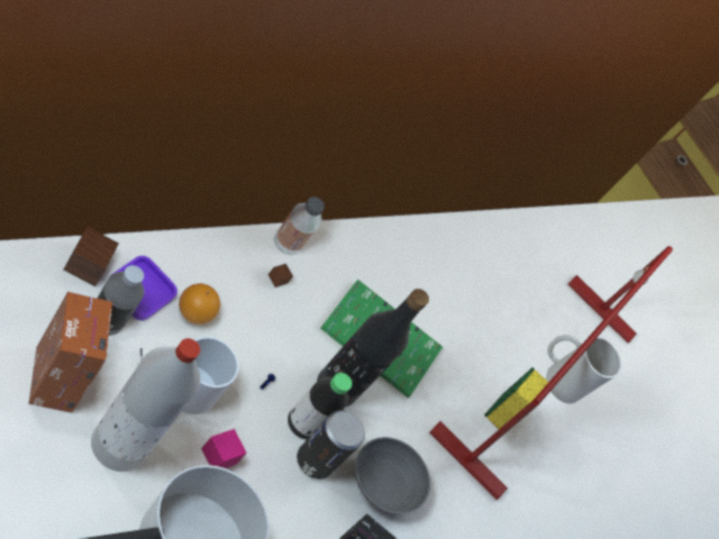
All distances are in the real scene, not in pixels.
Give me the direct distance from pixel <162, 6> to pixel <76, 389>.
Approximately 62cm.
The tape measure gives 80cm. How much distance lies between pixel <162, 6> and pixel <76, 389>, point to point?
80cm.
